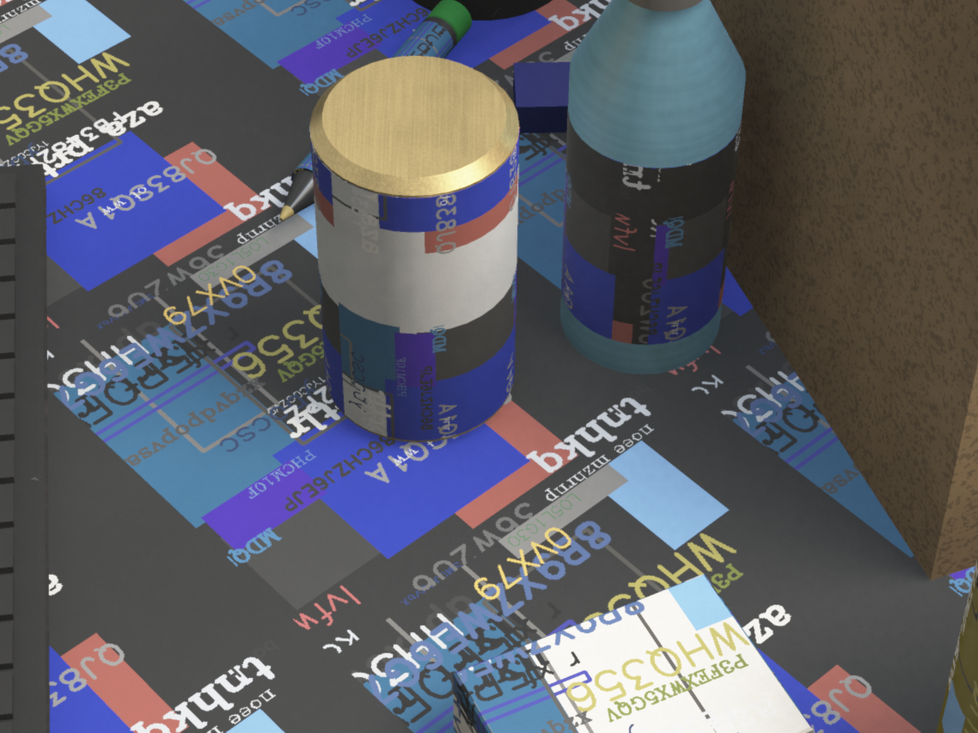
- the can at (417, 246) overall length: 13.3 centimetres
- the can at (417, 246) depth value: 77.2 centimetres
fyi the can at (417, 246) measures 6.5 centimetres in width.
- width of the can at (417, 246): 6.5 centimetres
